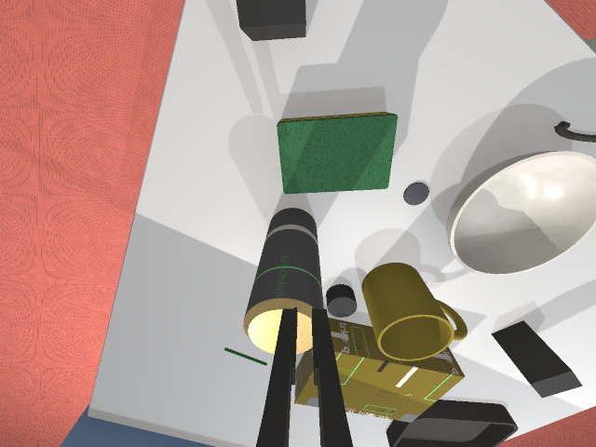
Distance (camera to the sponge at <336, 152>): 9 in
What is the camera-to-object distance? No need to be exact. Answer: The stated value is 9 in.
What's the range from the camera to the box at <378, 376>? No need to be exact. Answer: It's 15 in away.
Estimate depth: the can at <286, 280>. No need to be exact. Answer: That's 7 in.
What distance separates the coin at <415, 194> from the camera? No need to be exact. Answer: 11 in.
